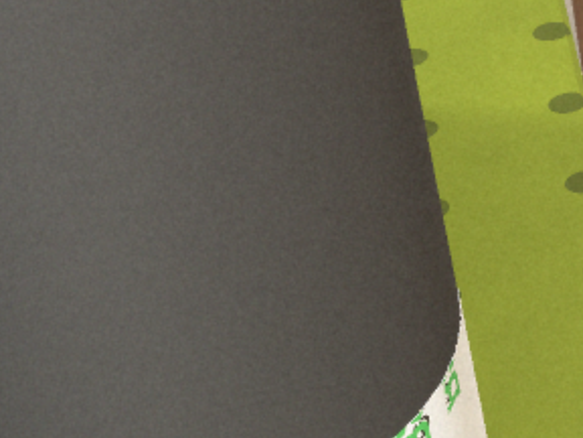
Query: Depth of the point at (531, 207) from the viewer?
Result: 68.3 cm
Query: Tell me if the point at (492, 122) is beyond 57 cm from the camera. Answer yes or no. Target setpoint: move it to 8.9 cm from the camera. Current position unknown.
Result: yes
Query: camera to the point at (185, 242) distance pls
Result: 32.3 cm
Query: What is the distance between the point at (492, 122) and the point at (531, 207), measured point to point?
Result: 4.8 cm
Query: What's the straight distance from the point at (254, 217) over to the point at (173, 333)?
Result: 1.9 cm
